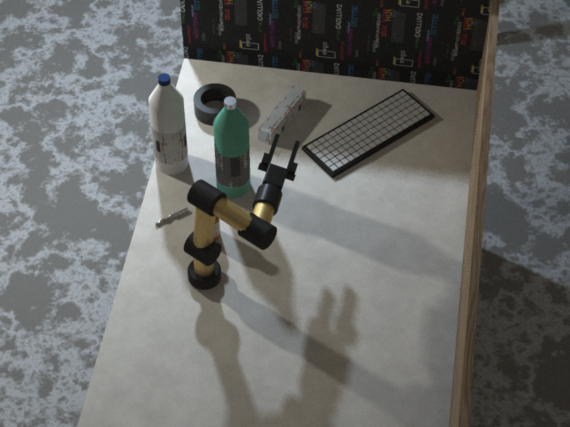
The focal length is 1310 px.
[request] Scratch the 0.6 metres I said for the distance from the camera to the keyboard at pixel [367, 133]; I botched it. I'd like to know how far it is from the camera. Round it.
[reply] about 3.5 metres
